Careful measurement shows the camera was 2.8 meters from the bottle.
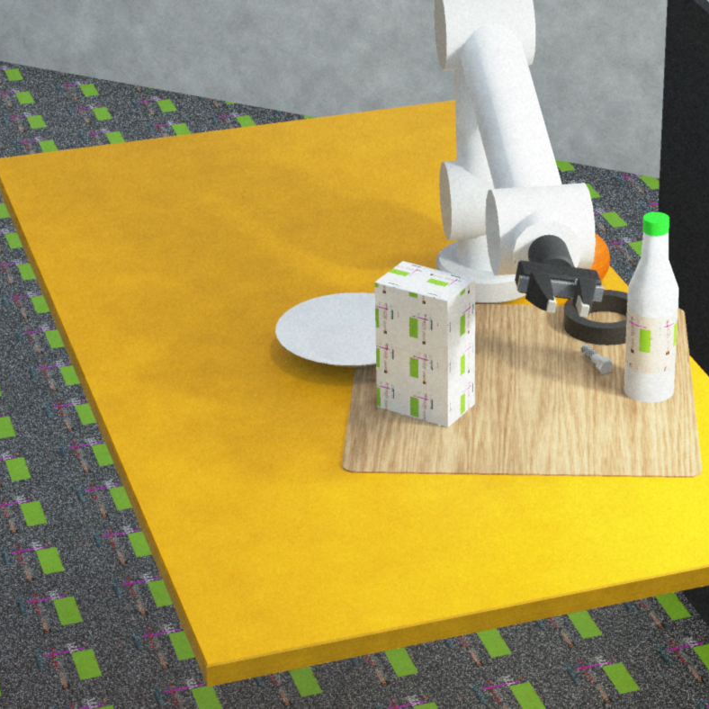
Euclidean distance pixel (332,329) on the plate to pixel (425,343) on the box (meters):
0.3
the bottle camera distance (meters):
2.8
